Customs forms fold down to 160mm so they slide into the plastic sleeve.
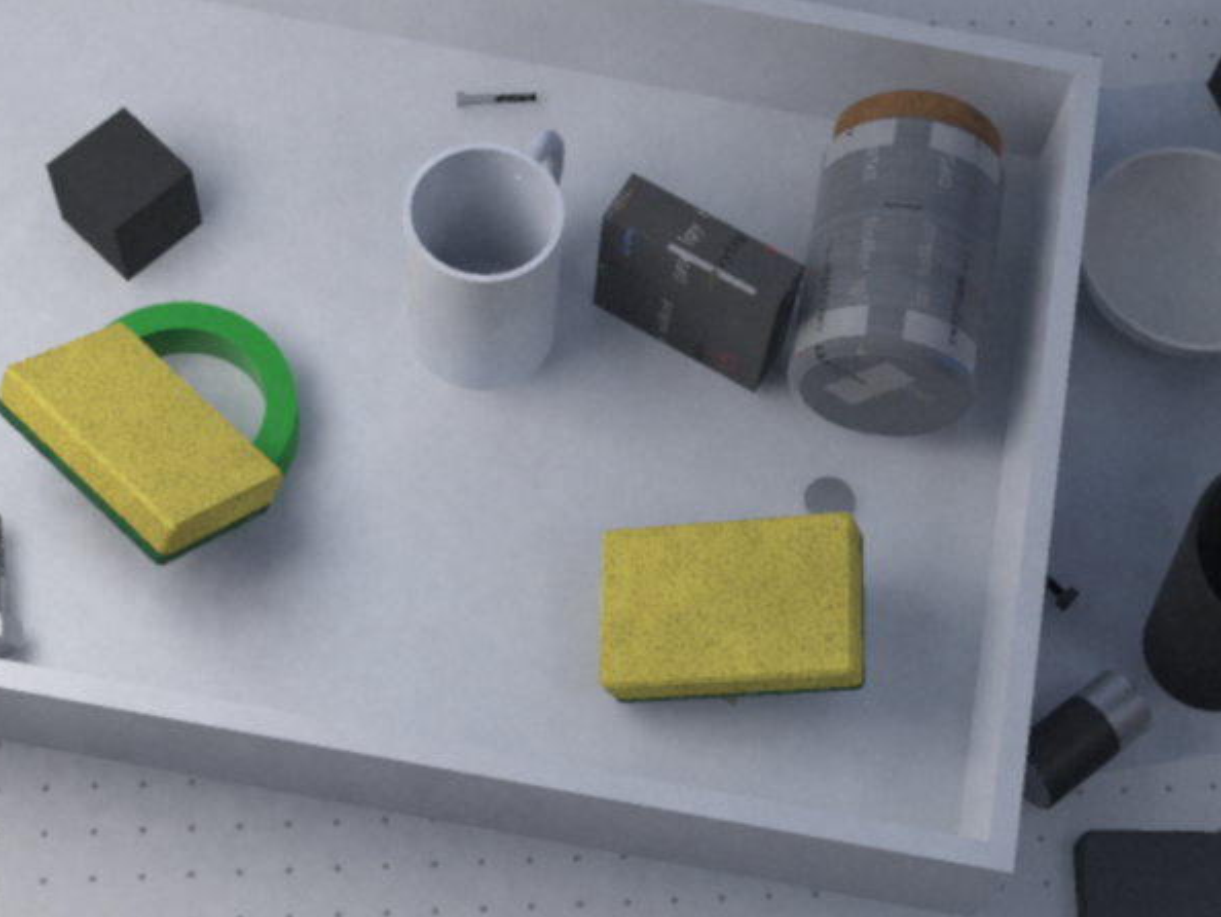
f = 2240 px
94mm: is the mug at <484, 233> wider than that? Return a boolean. false
